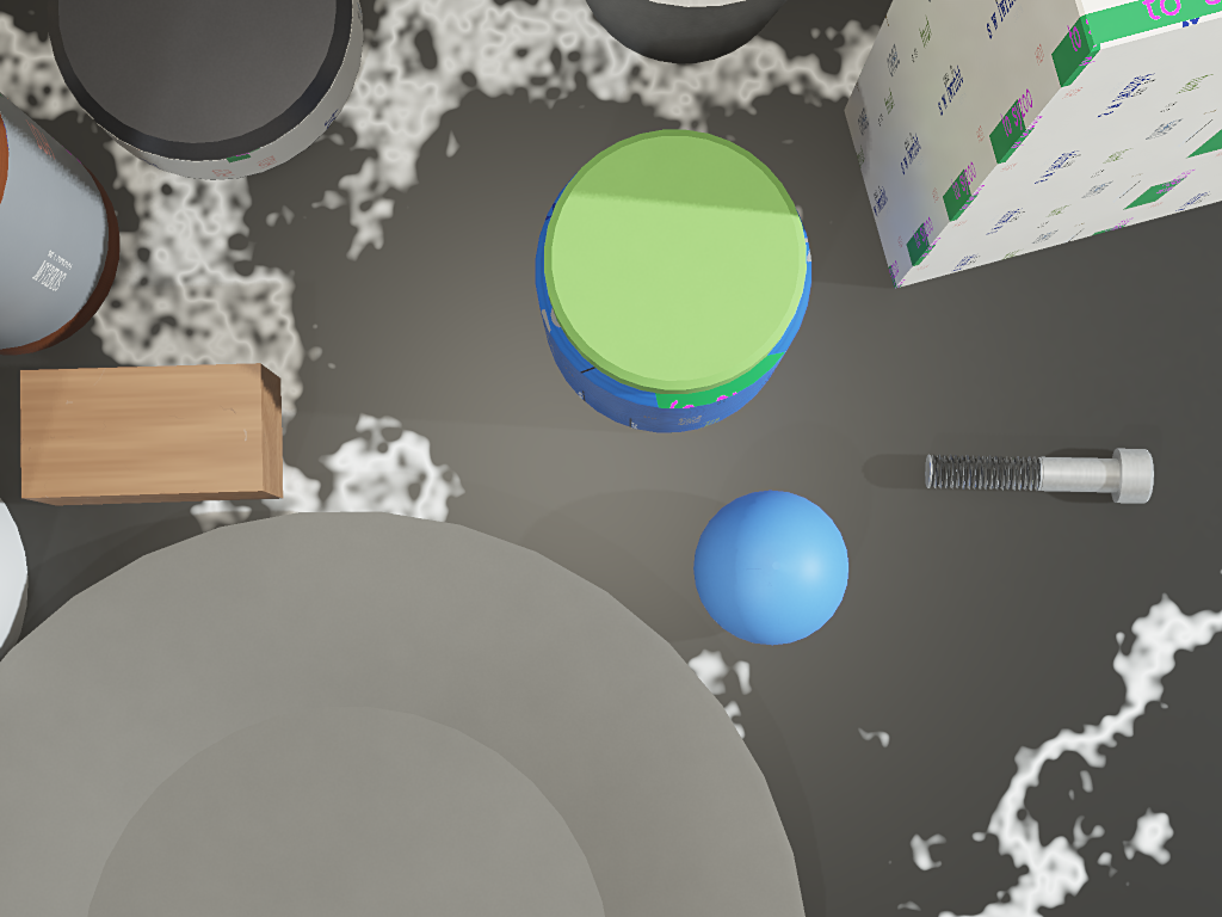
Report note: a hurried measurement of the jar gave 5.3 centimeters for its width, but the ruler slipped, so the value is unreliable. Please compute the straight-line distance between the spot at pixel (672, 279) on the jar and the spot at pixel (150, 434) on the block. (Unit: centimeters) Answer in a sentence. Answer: The direct distance between the spot at pixel (672, 279) on the jar and the spot at pixel (150, 434) on the block works out to 15.6 centimeters.
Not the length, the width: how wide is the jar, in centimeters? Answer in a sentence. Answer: Width-wise, the jar comes in at 7 centimeters.
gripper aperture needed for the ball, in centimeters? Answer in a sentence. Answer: For the ball, the width is 4.2 centimeters.
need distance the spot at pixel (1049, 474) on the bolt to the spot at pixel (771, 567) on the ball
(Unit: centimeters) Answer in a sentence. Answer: Taking depth into account, the spot at pixel (1049, 474) on the bolt and the spot at pixel (771, 567) on the ball are 9 centimeters apart.
